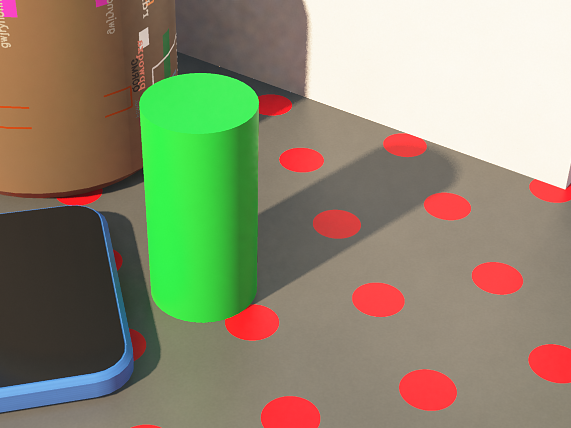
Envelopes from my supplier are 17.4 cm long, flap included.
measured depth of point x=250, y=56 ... 42 cm
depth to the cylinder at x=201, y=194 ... 28.7 cm
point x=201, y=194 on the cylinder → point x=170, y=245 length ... 2 cm
